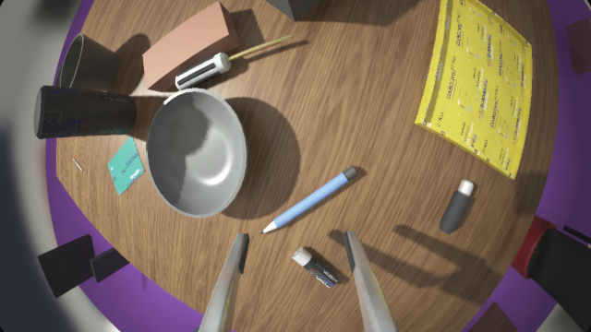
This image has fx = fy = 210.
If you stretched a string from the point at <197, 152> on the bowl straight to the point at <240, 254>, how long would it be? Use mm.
approx. 120 millimeters
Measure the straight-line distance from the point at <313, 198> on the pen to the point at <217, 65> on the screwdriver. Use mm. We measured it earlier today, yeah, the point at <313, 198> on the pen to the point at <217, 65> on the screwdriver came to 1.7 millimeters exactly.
It looks closer to 146 millimeters, so I'd double-check that 1.7 millimeters.
